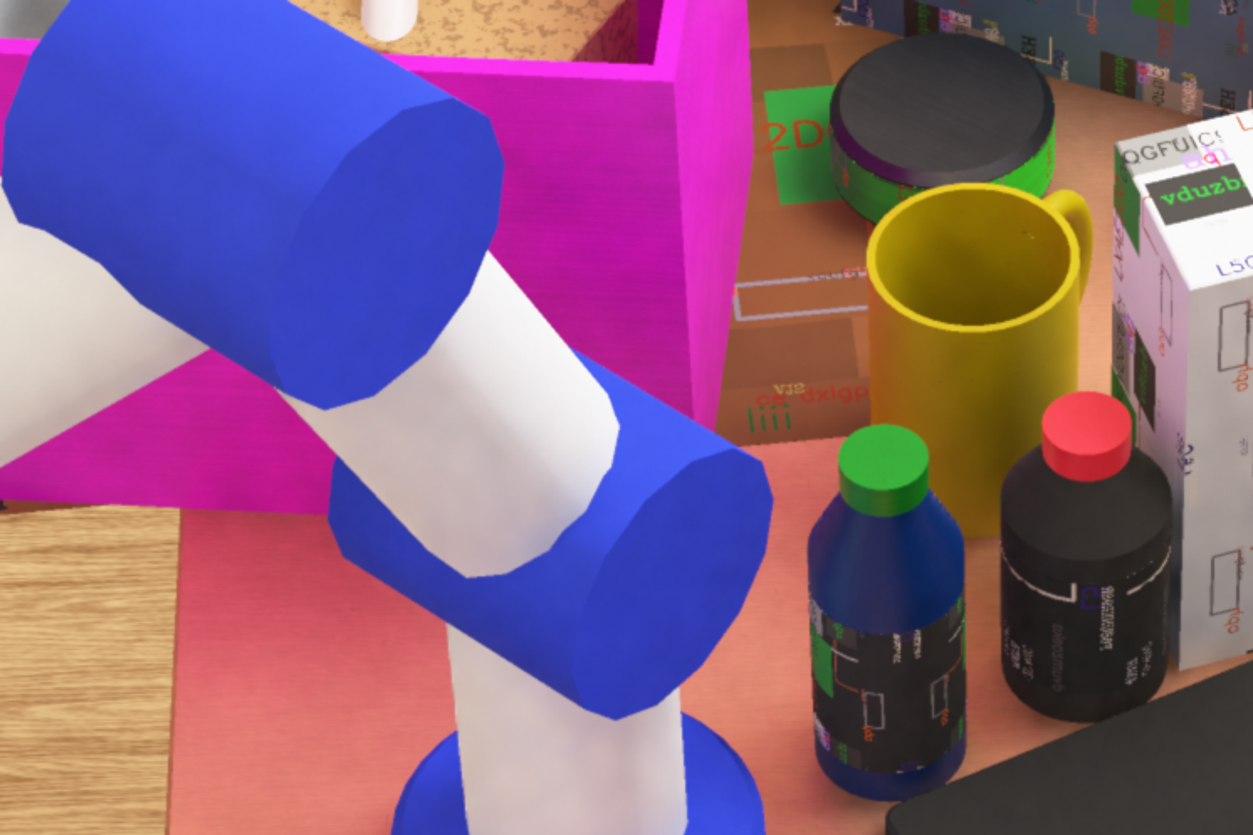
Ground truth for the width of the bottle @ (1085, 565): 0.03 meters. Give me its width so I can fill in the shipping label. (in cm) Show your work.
Actual size ≈ 3.0 cm (your figure)
There's nothing to calculate: the width is 3.0 cm.
